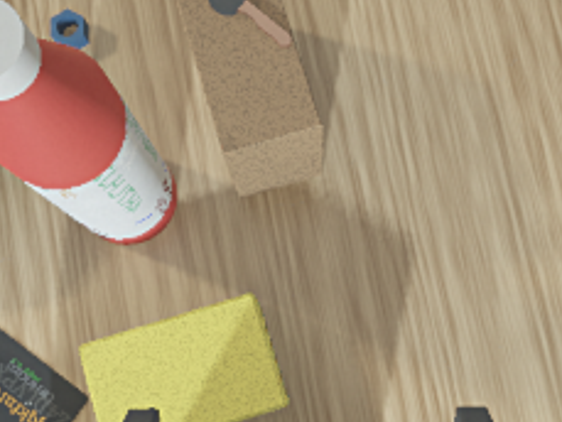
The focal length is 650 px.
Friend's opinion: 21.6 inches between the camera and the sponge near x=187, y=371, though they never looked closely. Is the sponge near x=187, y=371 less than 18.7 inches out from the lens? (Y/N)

Y

